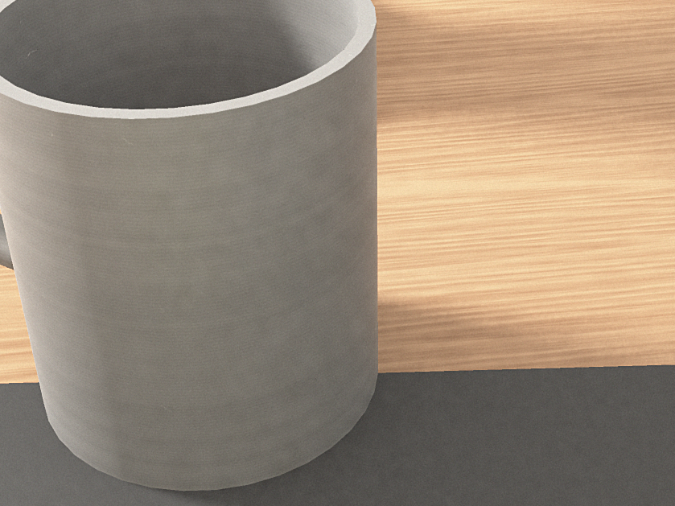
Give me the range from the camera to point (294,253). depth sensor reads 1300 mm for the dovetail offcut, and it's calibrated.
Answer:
197 mm
